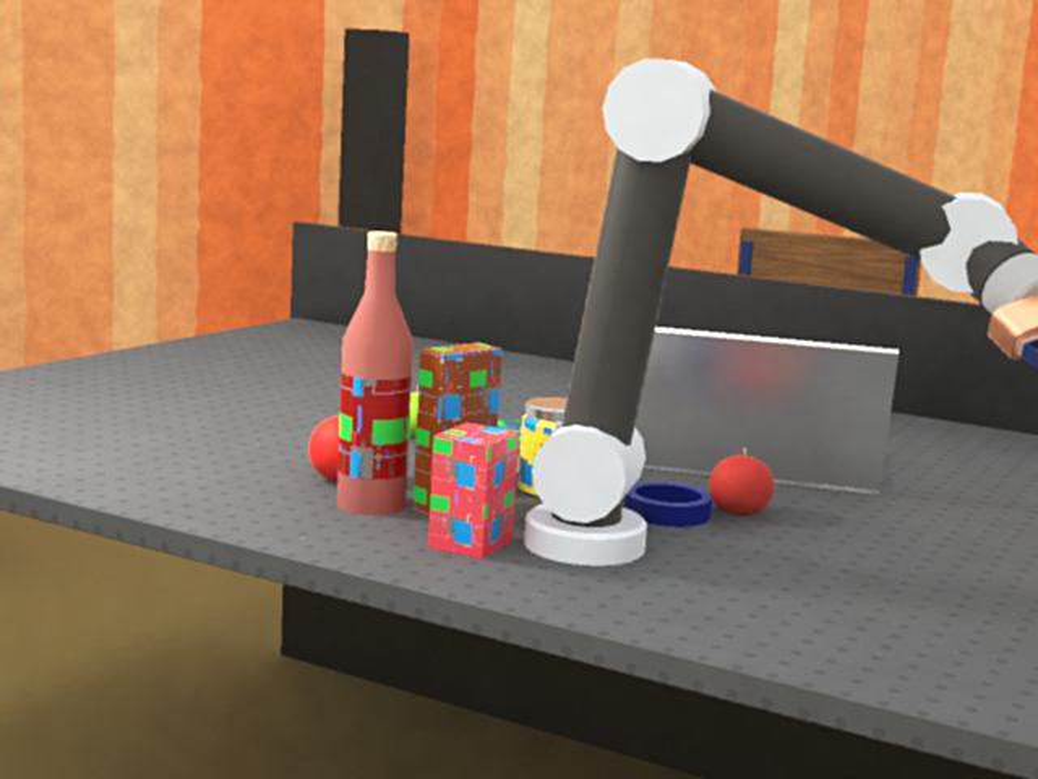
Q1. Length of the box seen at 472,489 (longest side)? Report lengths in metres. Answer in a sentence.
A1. The longest visible dimension of the box seen at 472,489 is 0.13 m.

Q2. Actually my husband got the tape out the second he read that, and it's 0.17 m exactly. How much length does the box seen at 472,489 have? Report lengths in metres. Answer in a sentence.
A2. The longest visible dimension of the box seen at 472,489 is 0.17 m.

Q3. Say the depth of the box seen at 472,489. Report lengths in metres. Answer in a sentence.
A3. In camera coordinates, the box seen at 472,489 has a depth of 1.9 m.

